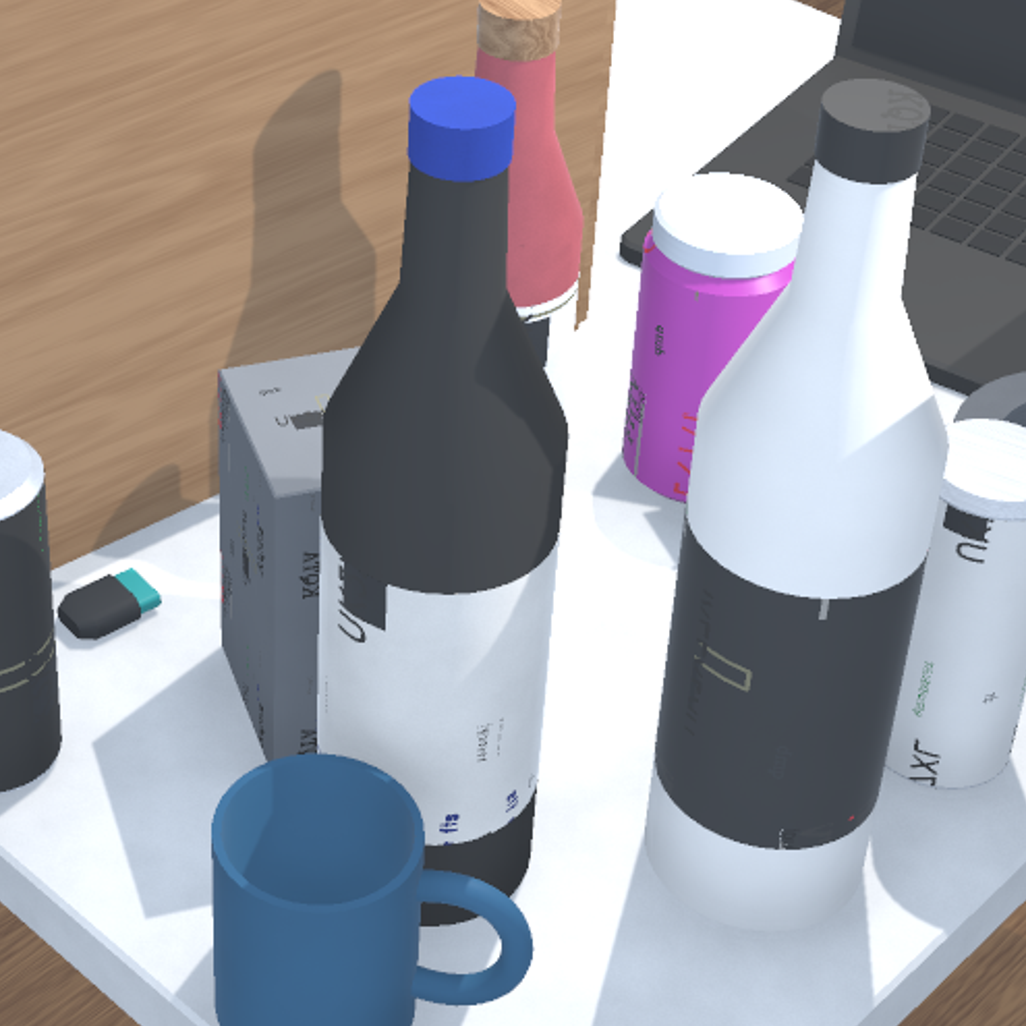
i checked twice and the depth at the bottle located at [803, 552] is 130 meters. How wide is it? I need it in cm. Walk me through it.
130 meters can't be right, so I'll go by the picture.
Depth ≈ 74.7 cm
Edge pixels: (691, 480), (931, 528)
Size in the image = sqrt((931 - 691)^2 + (528 - 480)^2) = 245 px
Focal length ≈ 2430 px
Actual size = depth * size in the image / focal length = 74.7 * 245 / 2430 = 7.5 cm
